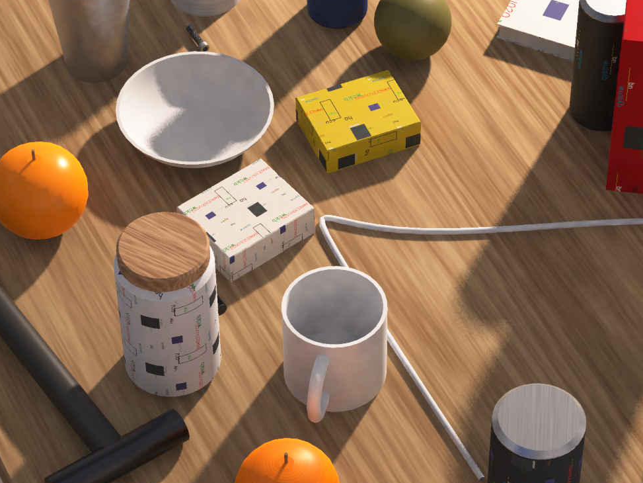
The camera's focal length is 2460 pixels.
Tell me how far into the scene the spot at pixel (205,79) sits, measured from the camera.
roughly 2.1 metres

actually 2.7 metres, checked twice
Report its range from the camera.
2.7 metres

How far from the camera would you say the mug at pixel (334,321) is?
roughly 2.47 metres

